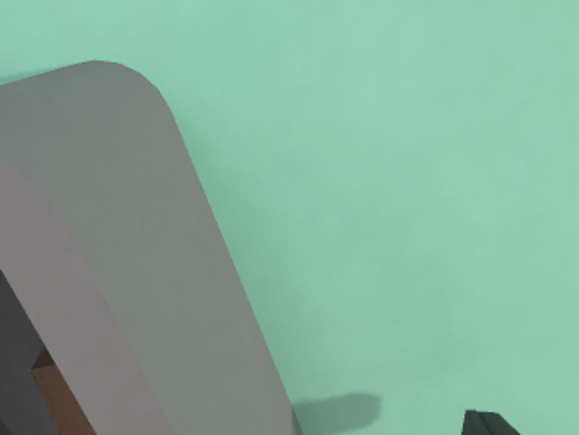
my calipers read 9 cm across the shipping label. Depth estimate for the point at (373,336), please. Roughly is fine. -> The depth is 11 cm.
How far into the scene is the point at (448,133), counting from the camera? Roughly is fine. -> Maybe 10 cm.
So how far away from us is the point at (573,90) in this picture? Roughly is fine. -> I'd say 10 cm.
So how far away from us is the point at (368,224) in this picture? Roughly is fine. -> Estimated at 11 cm.
